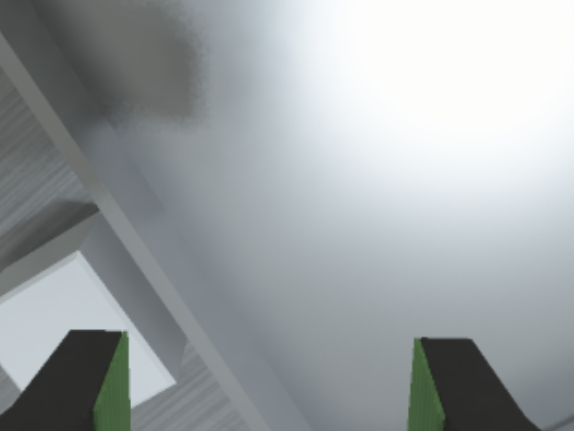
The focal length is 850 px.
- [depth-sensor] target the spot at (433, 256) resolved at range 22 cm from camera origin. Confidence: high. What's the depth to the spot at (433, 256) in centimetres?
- 22cm.
